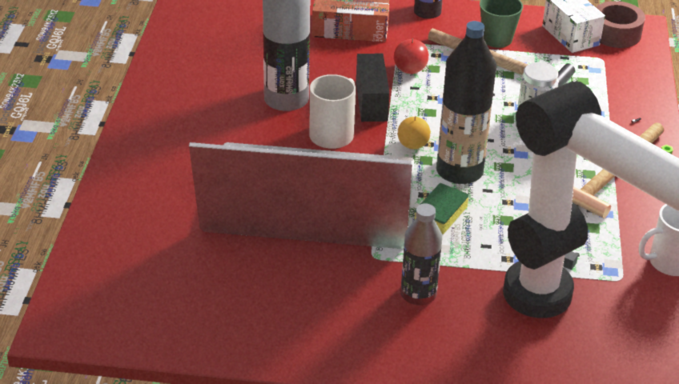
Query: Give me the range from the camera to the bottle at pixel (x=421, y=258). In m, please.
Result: 2.07 m.
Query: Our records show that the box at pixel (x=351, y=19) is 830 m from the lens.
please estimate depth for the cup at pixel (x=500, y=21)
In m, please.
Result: 2.67 m.
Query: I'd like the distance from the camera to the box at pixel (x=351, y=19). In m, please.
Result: That 830 m doesn't fit this picture. I'd estimate 2.7 m.
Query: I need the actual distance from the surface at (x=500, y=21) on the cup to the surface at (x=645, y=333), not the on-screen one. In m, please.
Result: 0.82 m.
